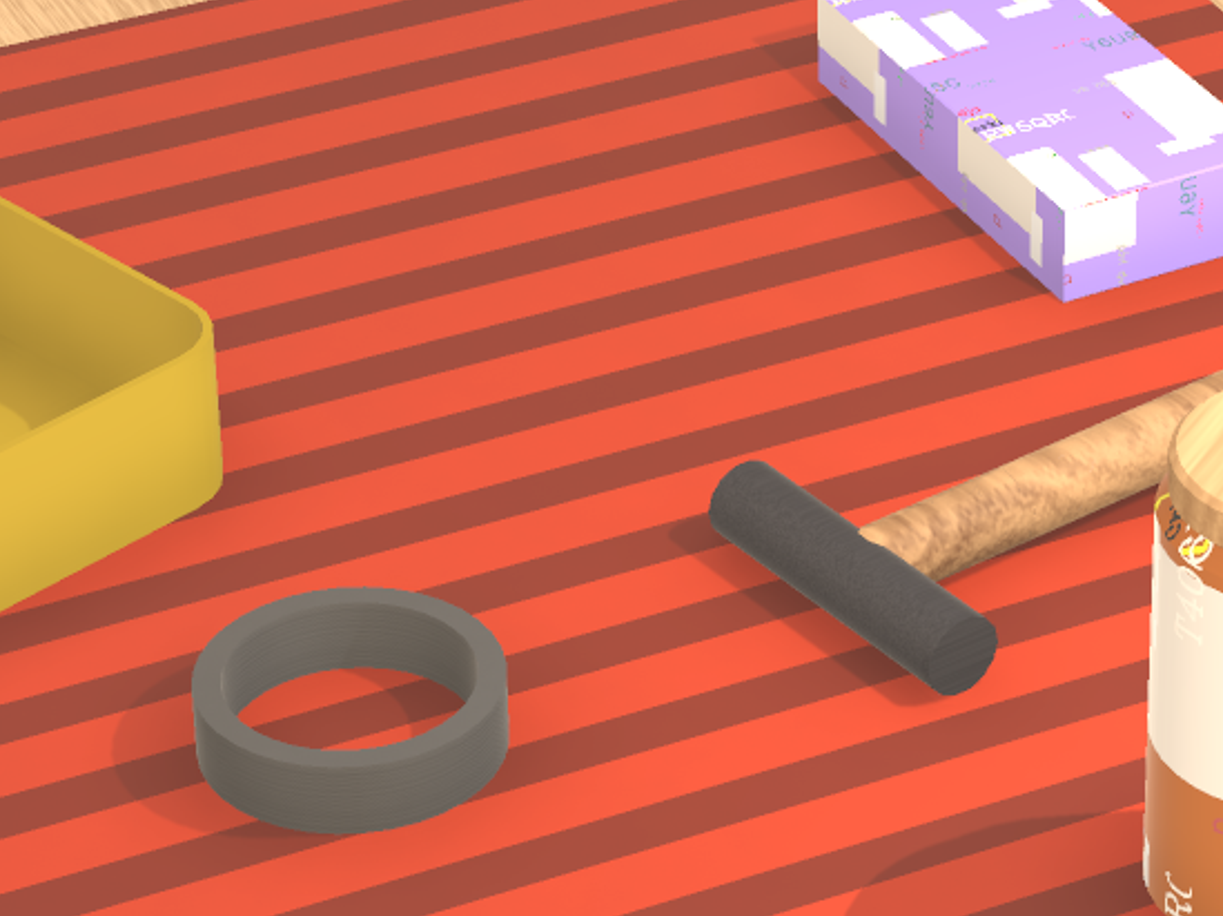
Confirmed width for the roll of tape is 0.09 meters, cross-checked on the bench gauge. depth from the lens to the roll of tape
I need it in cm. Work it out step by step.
Real size = 9.0 cm (given)
Opposite edges: (195, 716), (507, 703)
Size in the image = √((507 - 195)² + (716 - 703)²) = 312 px
Focal length ≈ 5740 px
Distance = focal length · real size / size in the image = 5740 · 9.0 / 312 = 165.6 cm
